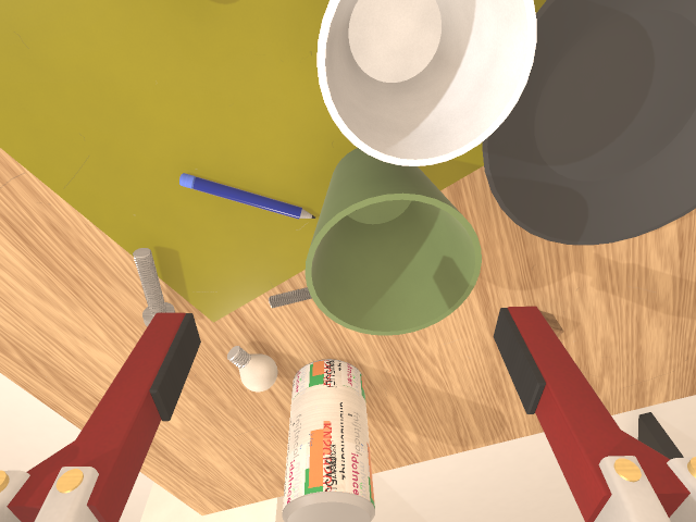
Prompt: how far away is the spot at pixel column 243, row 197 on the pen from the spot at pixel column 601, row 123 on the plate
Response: 8.9 inches

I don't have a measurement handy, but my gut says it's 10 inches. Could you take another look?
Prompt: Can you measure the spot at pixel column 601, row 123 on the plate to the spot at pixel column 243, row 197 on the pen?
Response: 8.9 inches

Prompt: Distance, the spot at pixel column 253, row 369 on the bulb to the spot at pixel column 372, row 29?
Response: 10.3 inches

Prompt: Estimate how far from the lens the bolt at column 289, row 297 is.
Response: 12.3 inches

